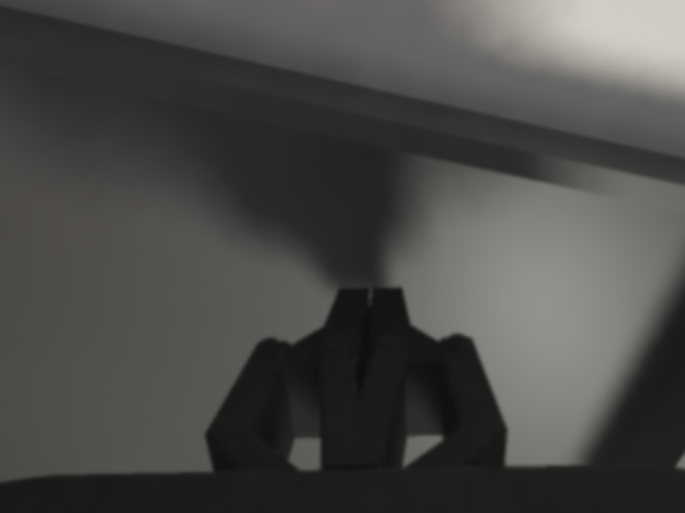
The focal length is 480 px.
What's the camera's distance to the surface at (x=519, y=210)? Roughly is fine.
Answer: 0.13 m
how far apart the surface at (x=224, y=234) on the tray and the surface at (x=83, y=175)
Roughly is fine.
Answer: 0.04 m
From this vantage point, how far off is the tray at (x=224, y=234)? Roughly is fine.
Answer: 0.15 m
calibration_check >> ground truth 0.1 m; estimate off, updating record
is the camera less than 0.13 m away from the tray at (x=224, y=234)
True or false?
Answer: true
